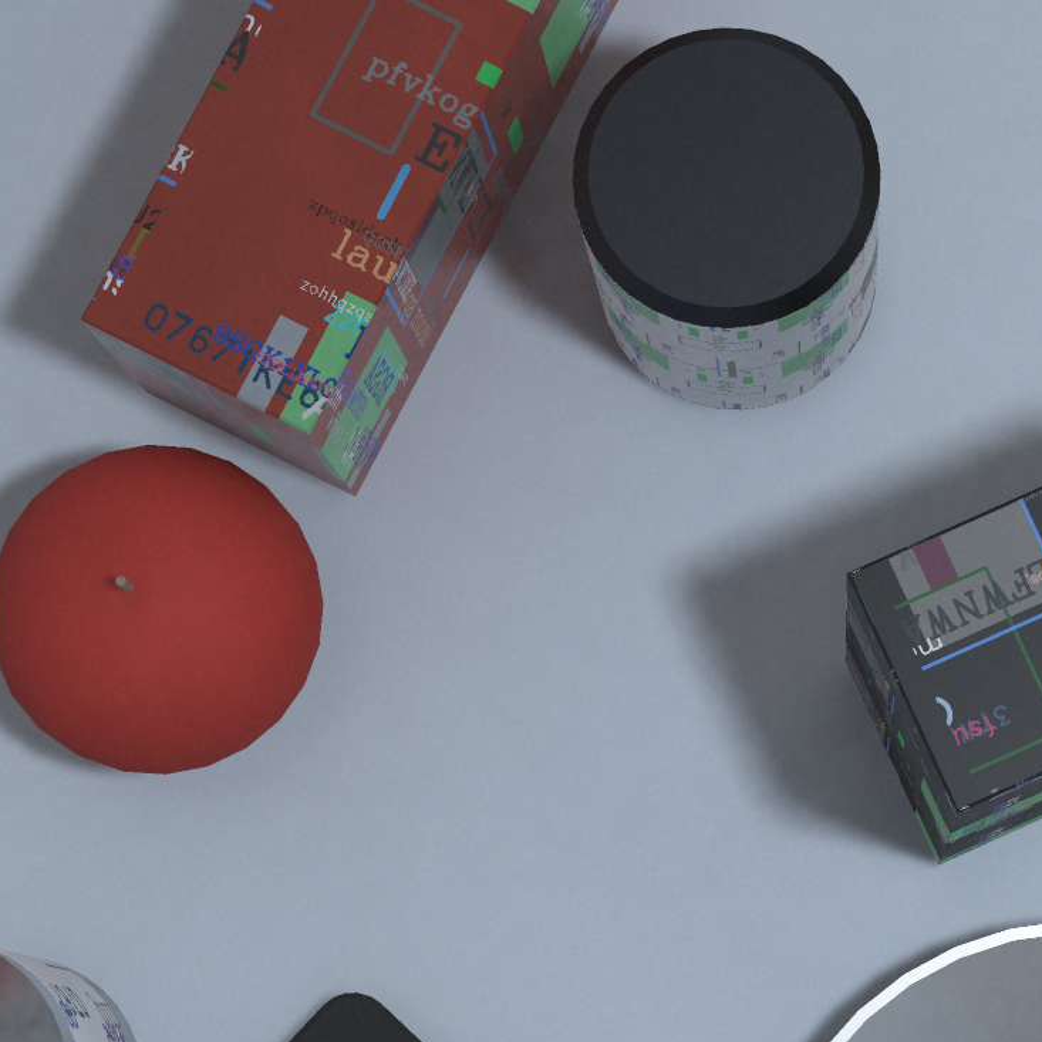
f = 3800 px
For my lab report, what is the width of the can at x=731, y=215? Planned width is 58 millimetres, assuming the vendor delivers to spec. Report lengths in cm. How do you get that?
Depth ≈ 90.7 cm
Edges: (577, 218), (877, 218)
Apparent size = 877 - 577 = 300 px
Physical size = depth * apparent size / focal length = 90.7 * 300 / 3800 = 7.2 cm
